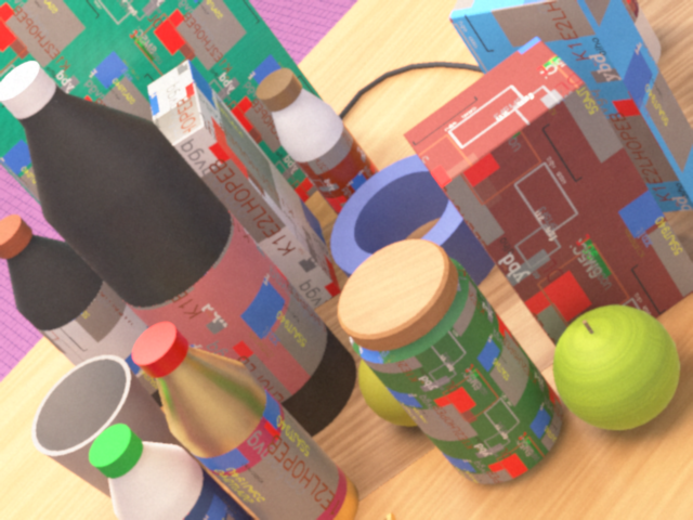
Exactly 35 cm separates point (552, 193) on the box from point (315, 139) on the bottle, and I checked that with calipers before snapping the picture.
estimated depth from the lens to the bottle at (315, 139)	142 cm
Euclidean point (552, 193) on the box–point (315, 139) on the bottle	35 cm
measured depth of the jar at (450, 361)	110 cm
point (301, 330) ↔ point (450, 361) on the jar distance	24 cm
